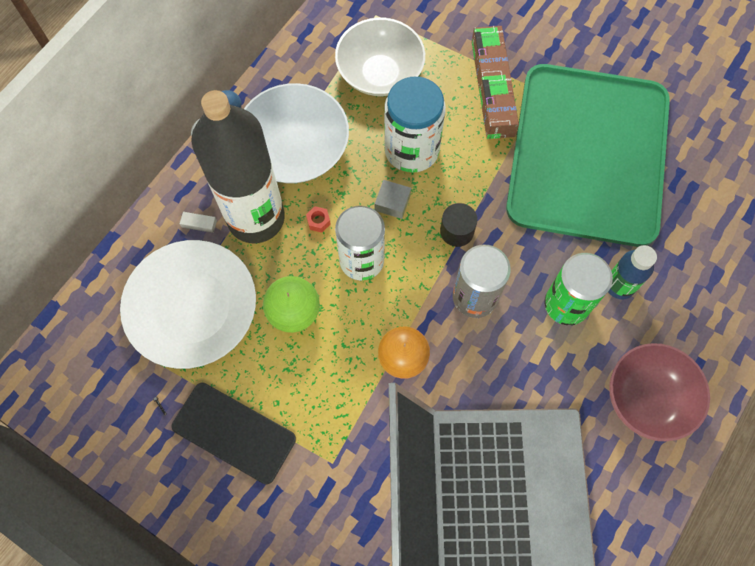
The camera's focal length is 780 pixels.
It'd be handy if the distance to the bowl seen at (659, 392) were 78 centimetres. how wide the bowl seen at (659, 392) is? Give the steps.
Depth ≈ 105.4 cm
Endpoints: (610, 392), (709, 392)
Apparent span = 709 − 610 = 99 px
True span = depth × apparent span / focal length = 105.4 × 99 / 780 = 13.4 cm
